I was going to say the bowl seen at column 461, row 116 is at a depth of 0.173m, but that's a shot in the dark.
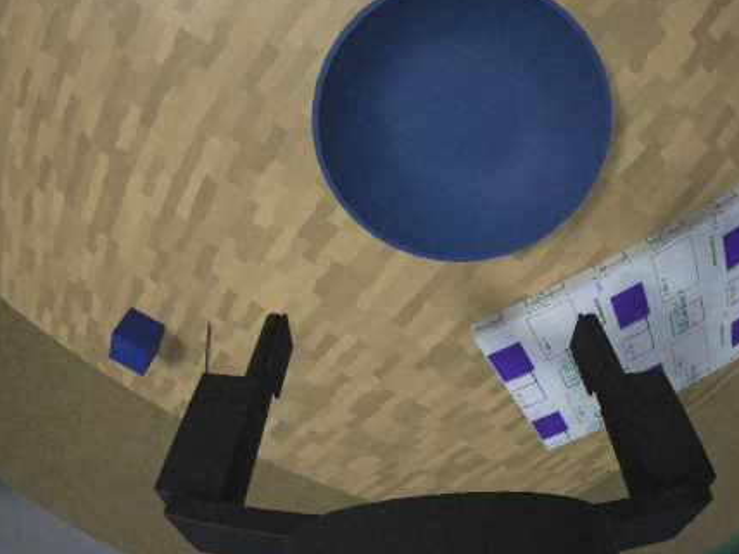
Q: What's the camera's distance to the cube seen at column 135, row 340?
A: Maybe 0.288m.
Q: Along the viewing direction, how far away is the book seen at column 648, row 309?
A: That's 0.258m.
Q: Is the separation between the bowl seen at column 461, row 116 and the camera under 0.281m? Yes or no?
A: Yes.
